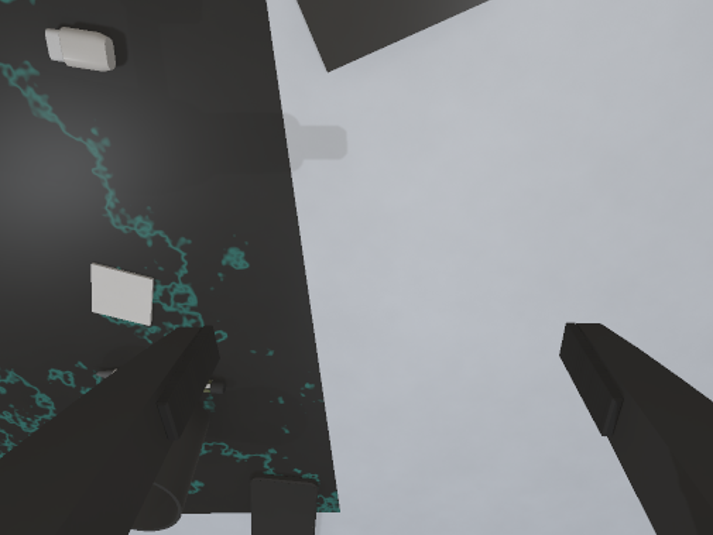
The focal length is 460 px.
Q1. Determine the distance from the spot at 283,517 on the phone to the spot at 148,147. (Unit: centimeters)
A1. 42 cm.

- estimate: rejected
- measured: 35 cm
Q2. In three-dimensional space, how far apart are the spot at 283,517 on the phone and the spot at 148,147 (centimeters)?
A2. 35 cm.

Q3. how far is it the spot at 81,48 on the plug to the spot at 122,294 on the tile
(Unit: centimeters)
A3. 16 cm.

